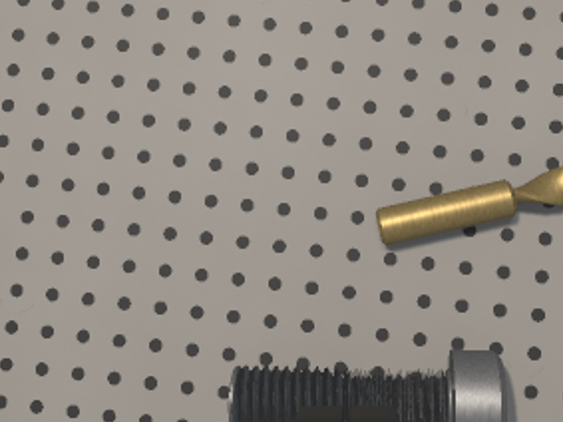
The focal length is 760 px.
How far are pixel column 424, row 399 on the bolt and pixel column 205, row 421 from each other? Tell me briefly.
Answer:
Straight line: 0.076 metres.
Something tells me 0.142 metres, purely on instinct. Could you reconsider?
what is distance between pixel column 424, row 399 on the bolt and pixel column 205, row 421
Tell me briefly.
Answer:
~0.076 metres
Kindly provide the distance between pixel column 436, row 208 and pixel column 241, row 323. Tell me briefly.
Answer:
It comes to 0.076 metres.
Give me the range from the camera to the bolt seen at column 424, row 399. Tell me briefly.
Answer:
0.226 metres.
